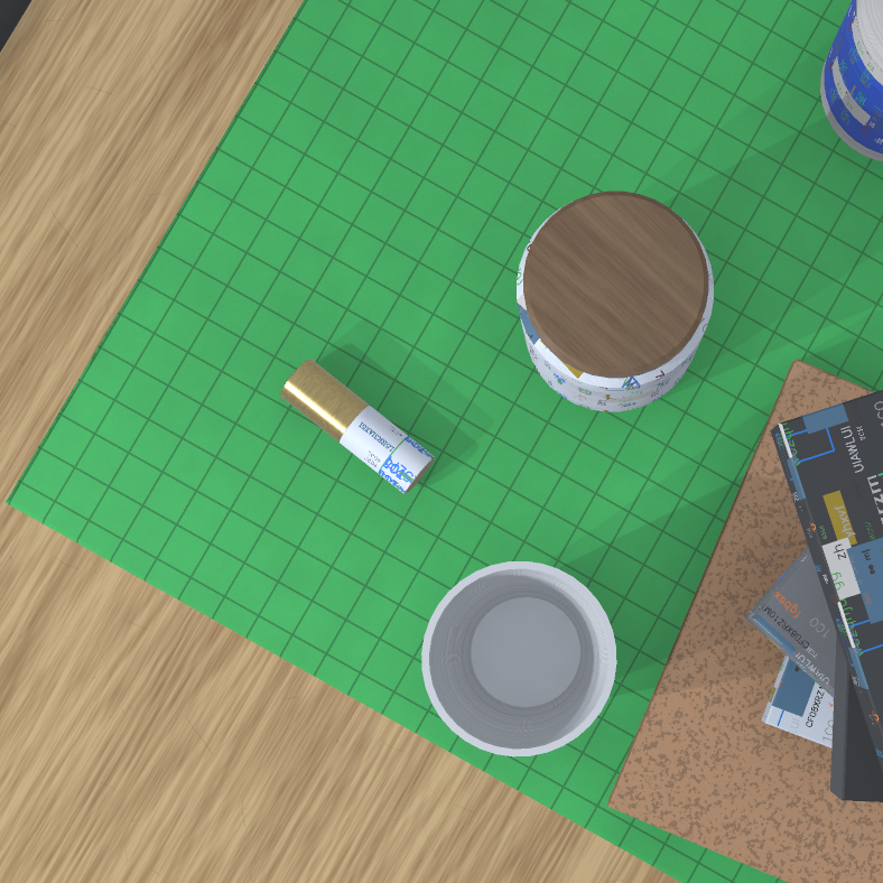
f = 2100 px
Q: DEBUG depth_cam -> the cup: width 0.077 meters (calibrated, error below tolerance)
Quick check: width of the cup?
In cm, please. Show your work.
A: Actual span ≈ 7.7 cm (as stated)
So the width is 7.7 cm.
